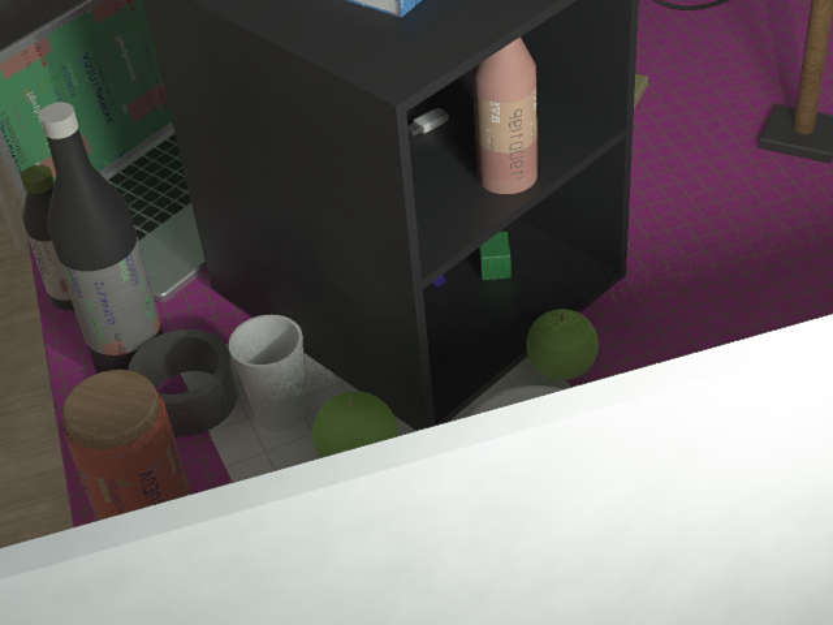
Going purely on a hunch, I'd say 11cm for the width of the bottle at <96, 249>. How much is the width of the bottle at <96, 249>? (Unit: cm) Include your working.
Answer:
Depth ≈ 126.5 cm
Opposite edges: (55, 248), (132, 222)
Apparent size = √((132 − 55)² + (248 − 222)²) = 81 px
Focal length ≈ 1380 px
Real size = depth × apparent size / focal length = 126.5 × 81 / 1380 = 7.4 cm
